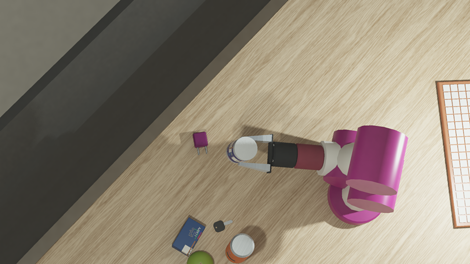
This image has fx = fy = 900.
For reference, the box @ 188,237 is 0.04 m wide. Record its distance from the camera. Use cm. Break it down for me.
Actual size: about 4.0 cm (your figure)
Edge pixels: (180, 231), (197, 242)
Apparent size = sqrt((197 - 180)^2 + (242 - 231)^2) = 20 px
Depth = focal length * actual size / apparent size = 900 * 4.0 / 20 = 180.0 cm
